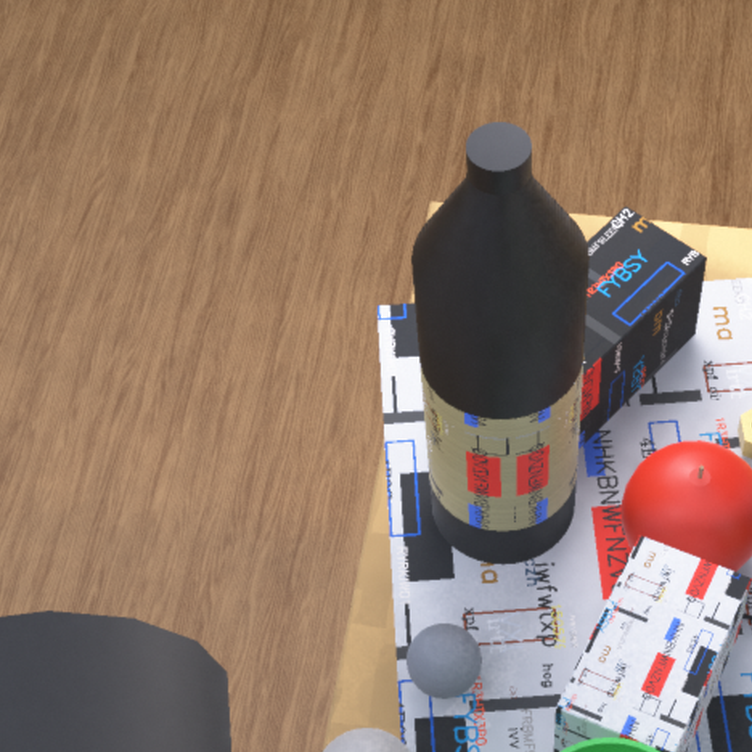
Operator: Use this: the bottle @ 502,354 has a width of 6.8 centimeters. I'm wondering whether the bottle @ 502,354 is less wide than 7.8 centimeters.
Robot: yep
